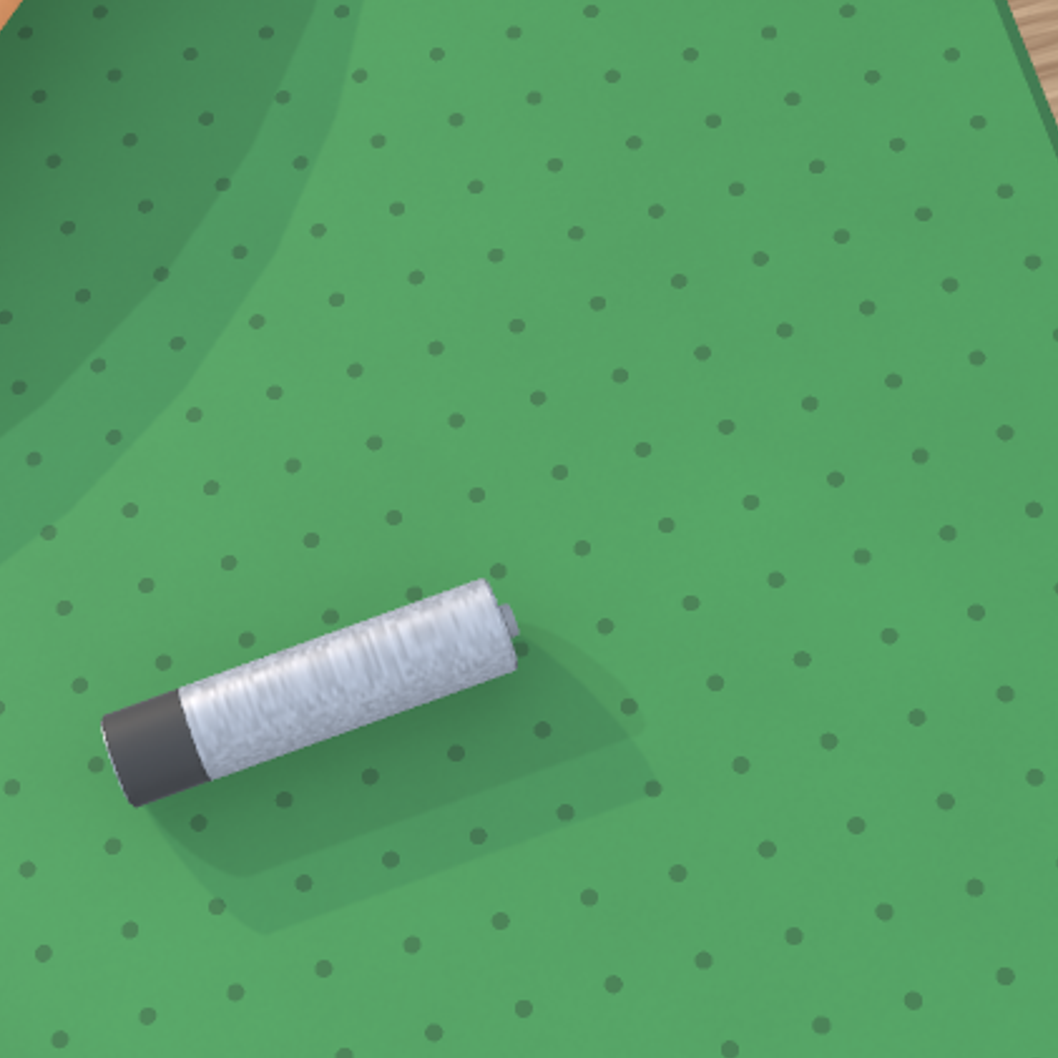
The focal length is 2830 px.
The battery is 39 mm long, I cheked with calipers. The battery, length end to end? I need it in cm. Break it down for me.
True size ~ 3.9 cm (as stated)
There's nothing to calculate: the length is 3.9 cm.
